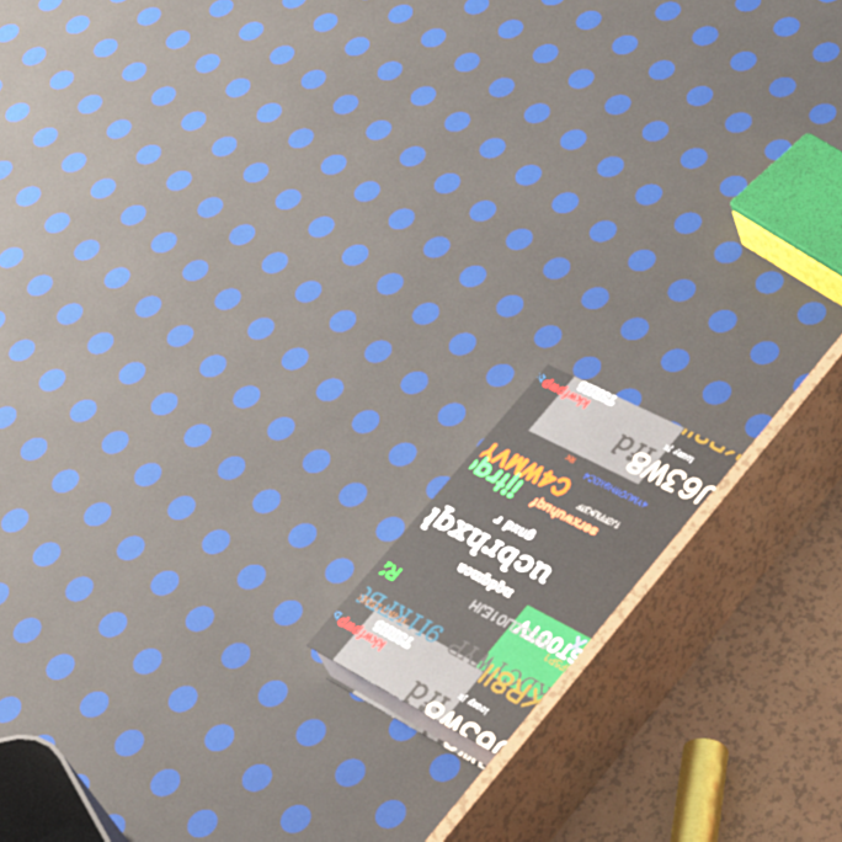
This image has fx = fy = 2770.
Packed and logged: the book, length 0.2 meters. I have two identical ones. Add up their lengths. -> That would be 0.4 meters.
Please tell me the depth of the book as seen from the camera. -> The depth is 1.36 meters.
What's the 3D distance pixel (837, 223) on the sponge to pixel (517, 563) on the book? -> Straight line: 0.25 meters.
